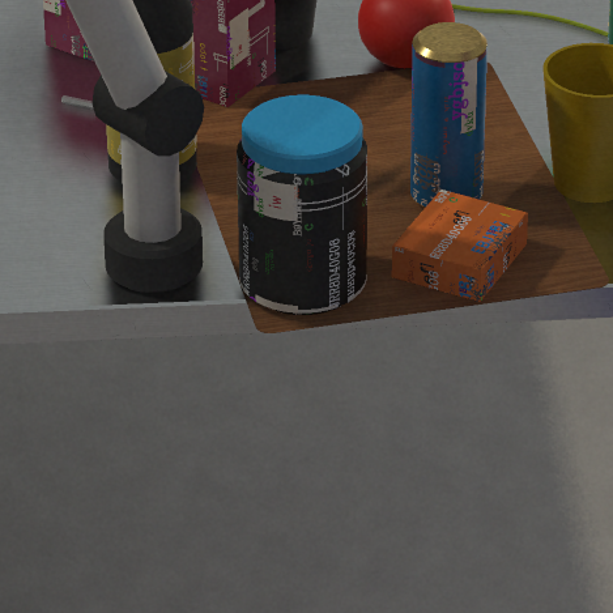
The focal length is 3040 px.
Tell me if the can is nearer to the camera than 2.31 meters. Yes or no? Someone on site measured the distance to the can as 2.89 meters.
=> No.
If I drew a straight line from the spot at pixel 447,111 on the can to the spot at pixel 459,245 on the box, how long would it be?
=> Straight line: 0.13 meters.
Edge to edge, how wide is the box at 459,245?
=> 0.1 meters
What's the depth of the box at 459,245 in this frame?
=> That's 2.84 meters.
